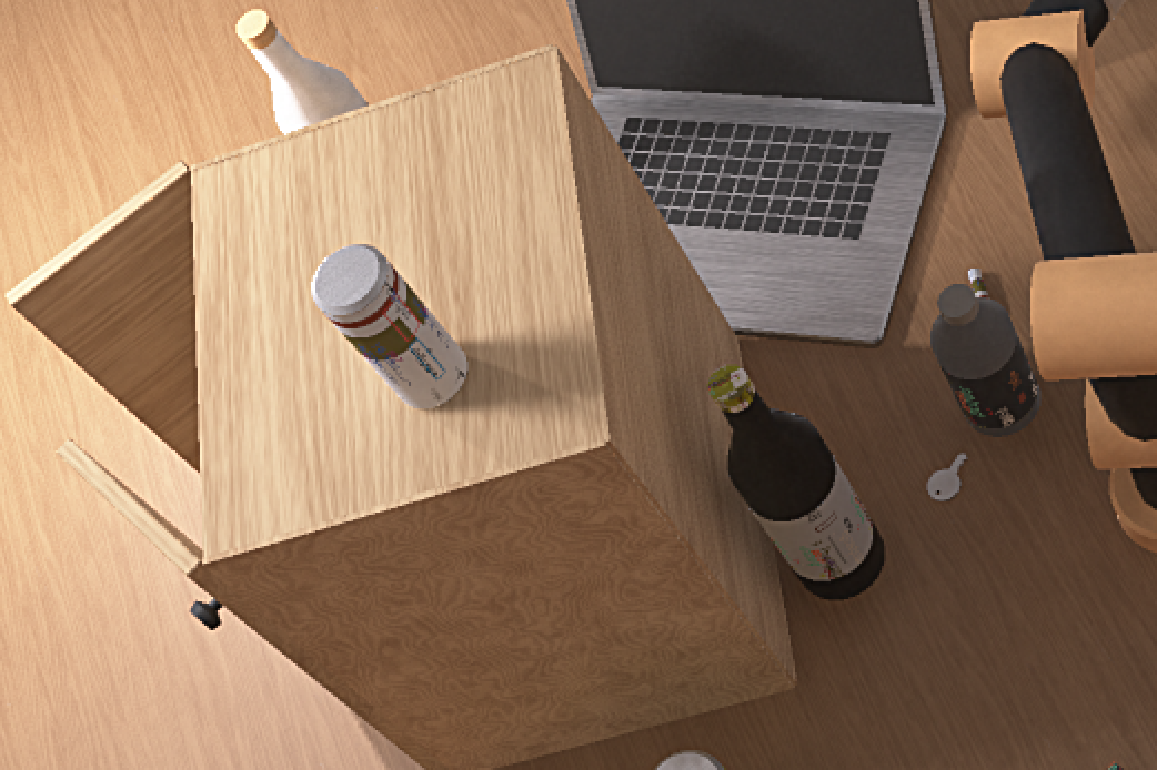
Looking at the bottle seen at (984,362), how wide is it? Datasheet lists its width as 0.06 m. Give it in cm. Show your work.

True size ≈ 6.0 cm (as stated)
There's nothing to calculate: the width is 6.0 cm.
